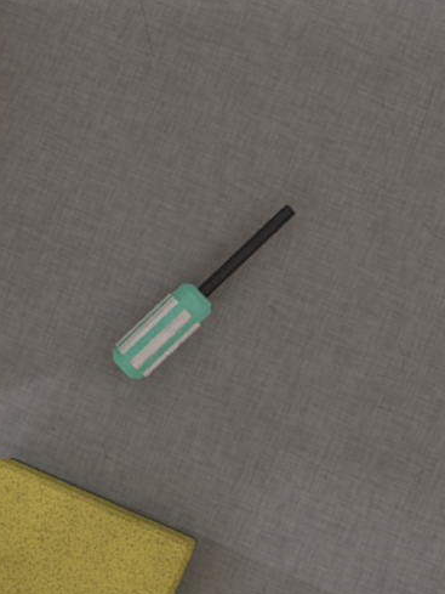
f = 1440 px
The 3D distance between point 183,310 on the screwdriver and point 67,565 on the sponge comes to 120 millimetres.
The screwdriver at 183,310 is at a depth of 637 millimetres.
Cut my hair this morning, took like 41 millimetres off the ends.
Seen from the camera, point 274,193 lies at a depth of 658 millimetres.
